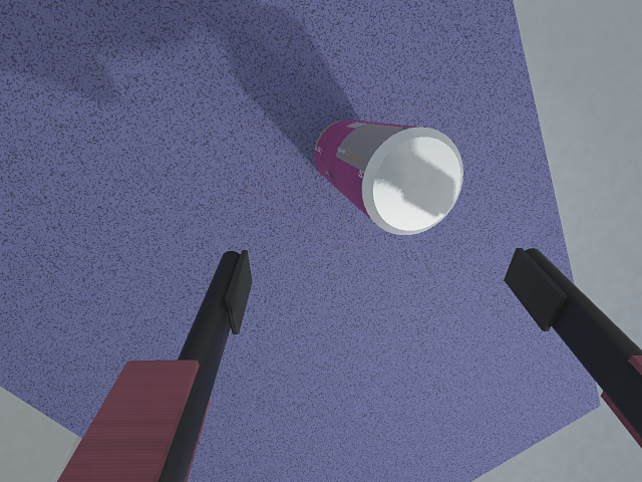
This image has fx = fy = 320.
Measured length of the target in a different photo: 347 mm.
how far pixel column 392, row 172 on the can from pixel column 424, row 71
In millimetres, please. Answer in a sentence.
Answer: The distance is about 166 millimetres.
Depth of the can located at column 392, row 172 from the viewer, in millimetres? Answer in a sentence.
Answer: The camera is 148 millimetres from the can located at column 392, row 172.
